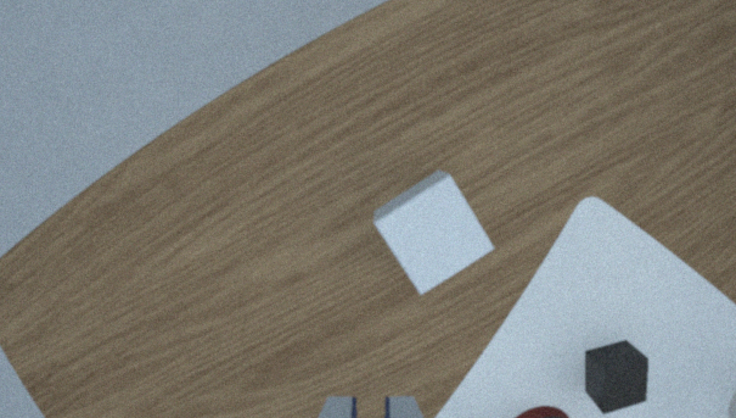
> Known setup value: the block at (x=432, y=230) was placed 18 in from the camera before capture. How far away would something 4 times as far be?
That would be 72 in.
